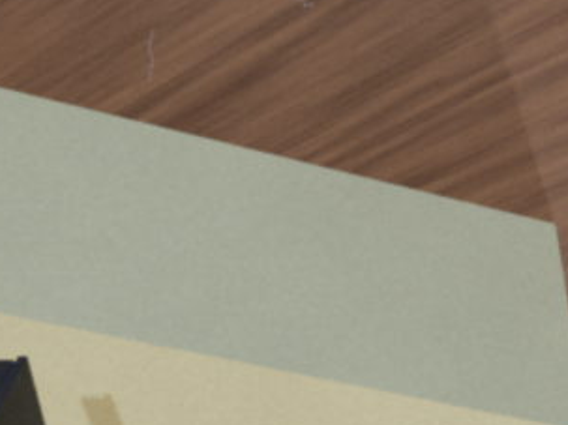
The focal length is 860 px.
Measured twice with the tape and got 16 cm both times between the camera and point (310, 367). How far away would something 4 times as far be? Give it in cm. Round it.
64
